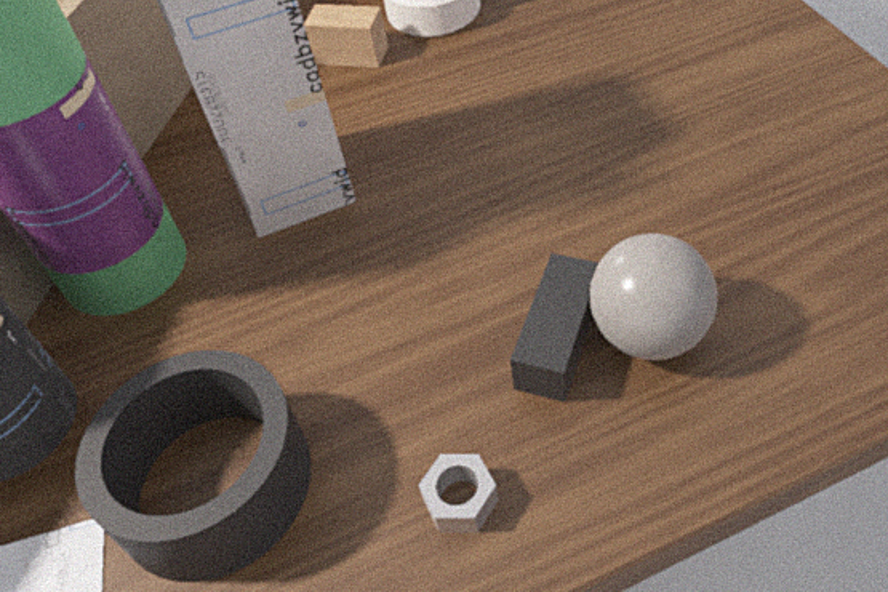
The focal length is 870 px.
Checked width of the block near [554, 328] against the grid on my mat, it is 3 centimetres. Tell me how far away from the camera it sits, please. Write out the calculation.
Actual size ≈ 3.0 cm (given)
Edges: (527, 317), (587, 336)
Apparent size = √((587 − 527)² + (336 − 317)²) = 63 px
Distance = focal length × actual size ÷ apparent size = 870 × 3.0 ÷ 63 = 41.4 cm
